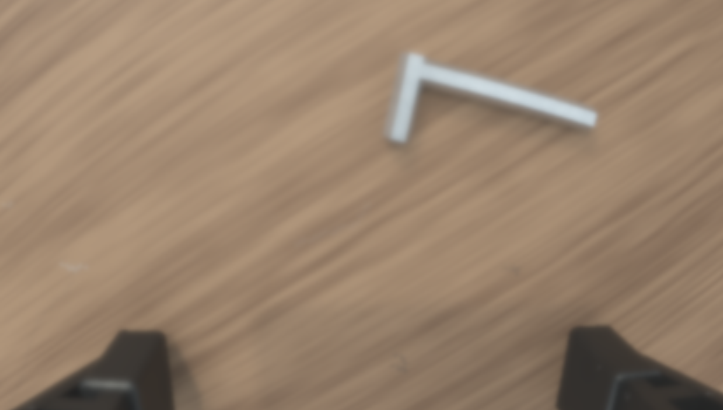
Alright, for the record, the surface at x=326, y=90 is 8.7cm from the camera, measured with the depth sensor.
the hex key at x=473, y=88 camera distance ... 8.5cm
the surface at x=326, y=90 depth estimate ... 8.7cm
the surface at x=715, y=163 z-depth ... 9.6cm
